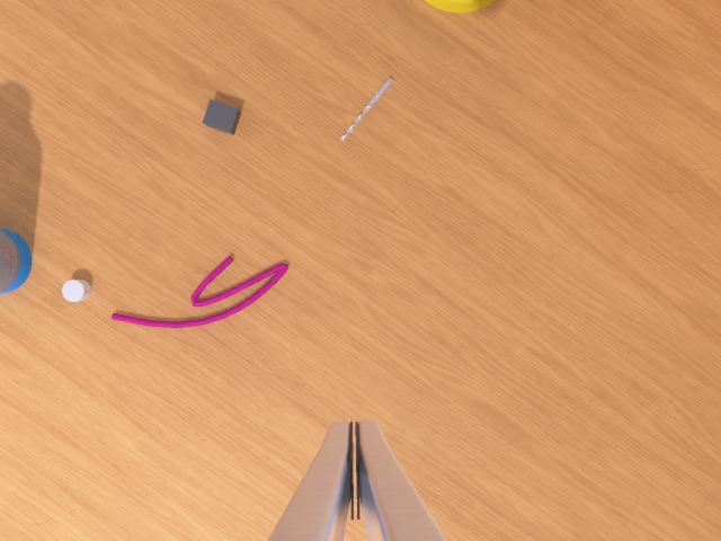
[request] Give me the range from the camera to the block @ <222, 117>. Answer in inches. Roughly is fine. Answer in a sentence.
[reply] The camera sees the block @ <222, 117> at a depth of 16 inches.
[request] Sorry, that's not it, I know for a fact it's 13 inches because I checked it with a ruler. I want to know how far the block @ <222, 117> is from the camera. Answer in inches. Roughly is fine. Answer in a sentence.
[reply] The camera sees the block @ <222, 117> at a depth of 13 inches.
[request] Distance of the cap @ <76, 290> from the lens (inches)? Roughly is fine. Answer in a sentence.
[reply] The range from the camera to the cap @ <76, 290> is 13 inches.
